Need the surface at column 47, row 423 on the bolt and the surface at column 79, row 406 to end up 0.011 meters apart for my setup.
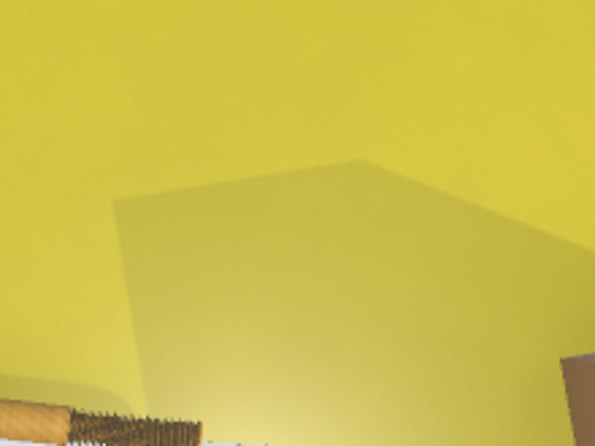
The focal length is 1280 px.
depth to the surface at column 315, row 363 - 0.262 meters
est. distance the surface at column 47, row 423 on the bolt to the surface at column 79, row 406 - 0.015 meters
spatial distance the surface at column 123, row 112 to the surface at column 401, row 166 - 0.058 meters
